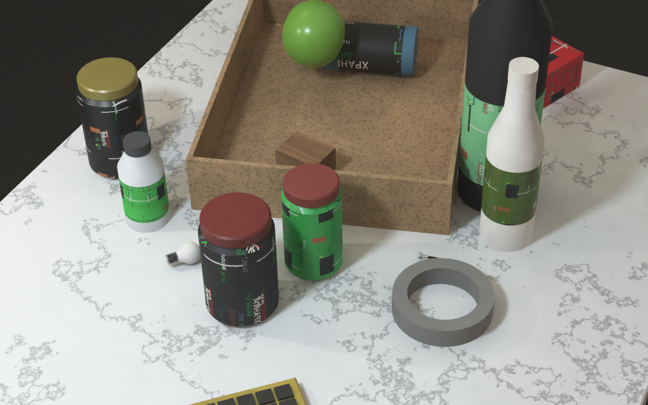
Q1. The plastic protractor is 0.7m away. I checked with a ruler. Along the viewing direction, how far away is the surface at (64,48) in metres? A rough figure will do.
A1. I'd estimate 3m.

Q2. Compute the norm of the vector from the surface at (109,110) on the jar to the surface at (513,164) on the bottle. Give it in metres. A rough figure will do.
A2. About 0.5m, straight-line.

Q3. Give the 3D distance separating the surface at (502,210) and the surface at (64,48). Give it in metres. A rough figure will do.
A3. I'd say 1.9m.

